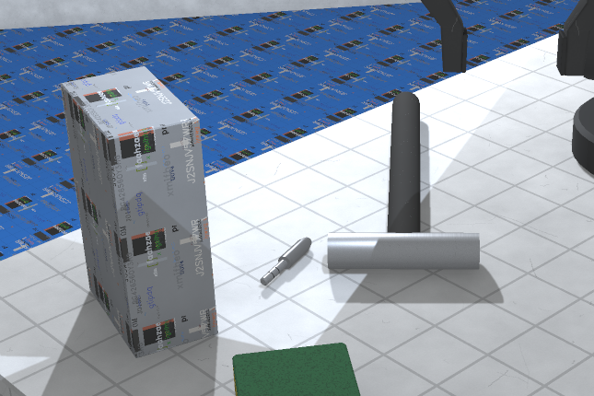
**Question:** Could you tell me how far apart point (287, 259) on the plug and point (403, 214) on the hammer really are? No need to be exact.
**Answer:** I get 4 inches.

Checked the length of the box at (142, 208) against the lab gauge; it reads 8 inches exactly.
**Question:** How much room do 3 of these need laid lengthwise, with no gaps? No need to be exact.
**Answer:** It works out to 24 inches.

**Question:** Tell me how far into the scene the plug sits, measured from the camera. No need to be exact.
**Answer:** 41 inches.

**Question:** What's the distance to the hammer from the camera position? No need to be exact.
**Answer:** 42 inches.

